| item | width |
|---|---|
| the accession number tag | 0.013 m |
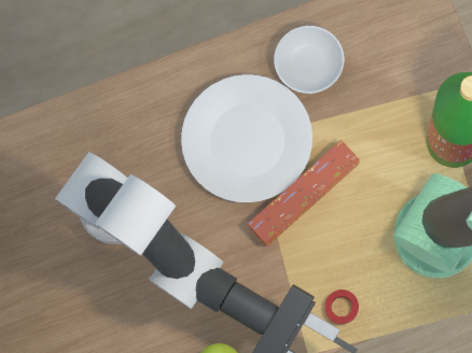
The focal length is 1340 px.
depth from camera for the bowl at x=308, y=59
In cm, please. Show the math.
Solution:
True span ≈ 10.7 cm
Edge pixels: (285, 83), (333, 35)
Apparent span = √((333 − 285)² + (83 − 35)²) = 68 px
Depth = focal length × true span ÷ apparent span = 1340 × 10.7 ÷ 68 = 210.9 cm
